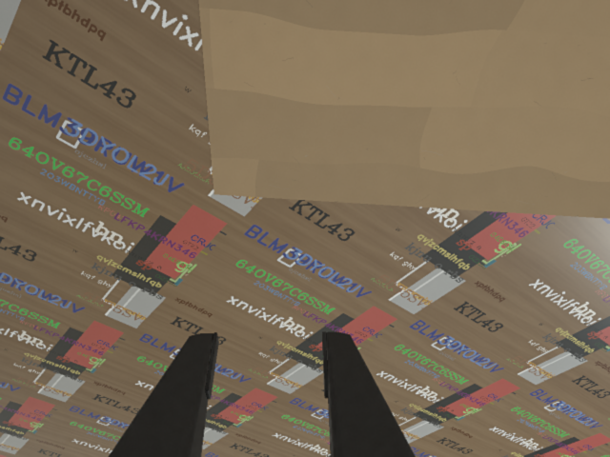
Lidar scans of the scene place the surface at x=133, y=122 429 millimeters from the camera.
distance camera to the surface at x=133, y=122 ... 429 millimeters
